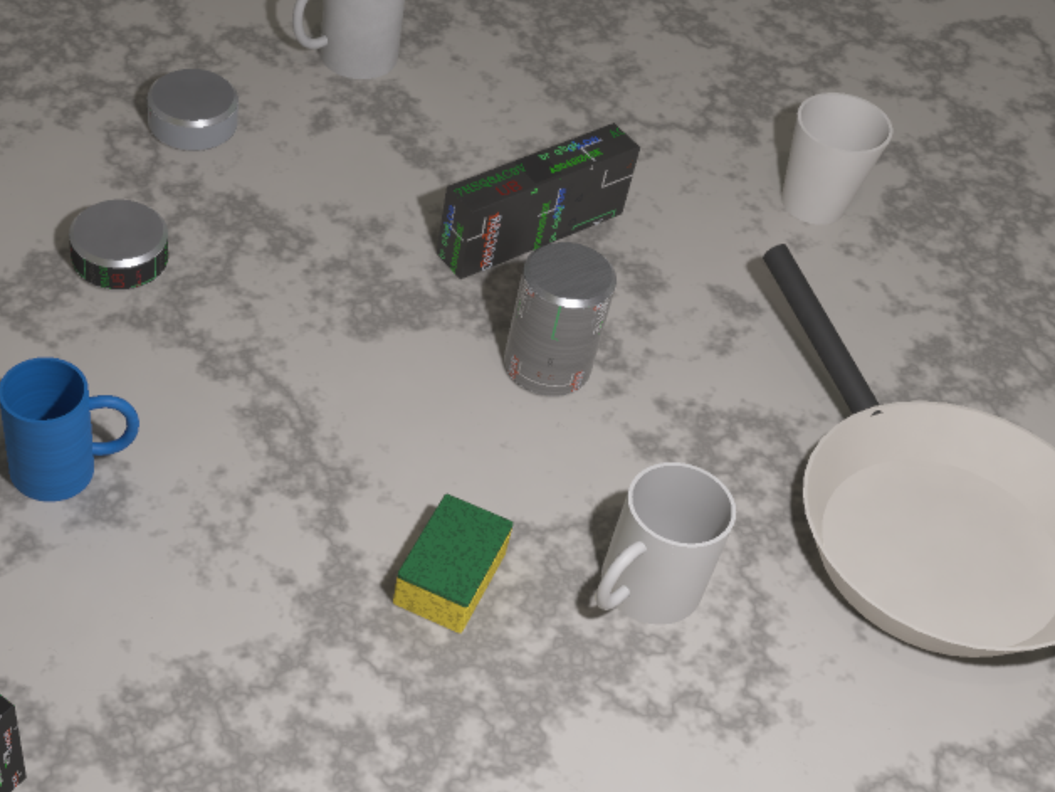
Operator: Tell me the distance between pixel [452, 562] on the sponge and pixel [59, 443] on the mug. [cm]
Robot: Approx. 30.4 cm
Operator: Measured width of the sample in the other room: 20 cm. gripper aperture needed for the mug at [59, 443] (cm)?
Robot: Approx. 9.5 cm
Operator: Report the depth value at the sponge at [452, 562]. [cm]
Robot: Approx. 119.1 cm
